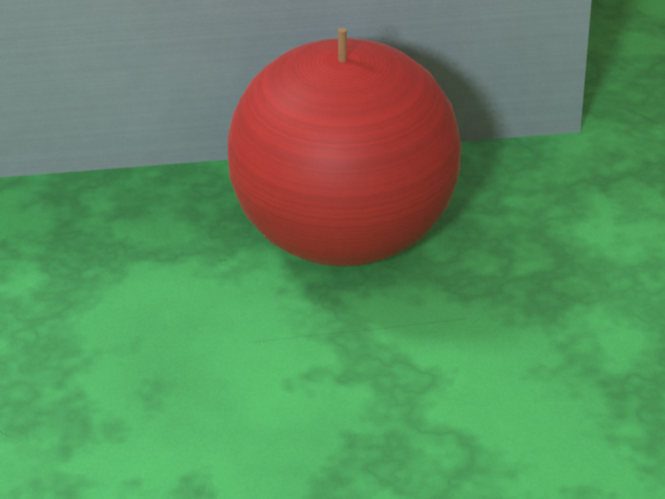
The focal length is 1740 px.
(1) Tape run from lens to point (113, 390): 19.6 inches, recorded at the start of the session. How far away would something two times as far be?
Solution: That would be 39.2 inches.
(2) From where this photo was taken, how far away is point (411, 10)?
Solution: Along the camera's viewing axis, point (411, 10) is 22.1 inches out.
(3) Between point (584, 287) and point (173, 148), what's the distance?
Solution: The segment joining point (584, 287) and point (173, 148) has a length of 5.8 inches.
